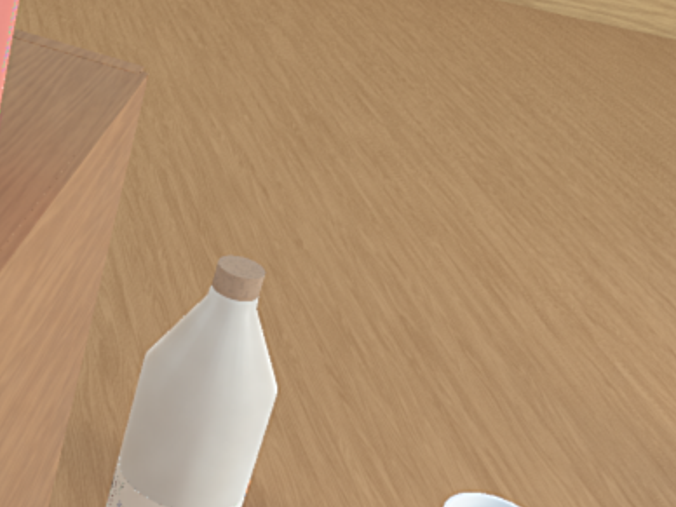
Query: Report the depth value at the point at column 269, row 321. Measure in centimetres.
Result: about 143 cm
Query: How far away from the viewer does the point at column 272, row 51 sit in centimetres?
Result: about 247 cm
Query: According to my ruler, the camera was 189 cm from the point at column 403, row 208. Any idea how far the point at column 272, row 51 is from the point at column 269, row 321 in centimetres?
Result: about 115 cm
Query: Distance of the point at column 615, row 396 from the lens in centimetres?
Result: about 152 cm
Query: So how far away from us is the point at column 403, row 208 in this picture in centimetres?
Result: 189 cm
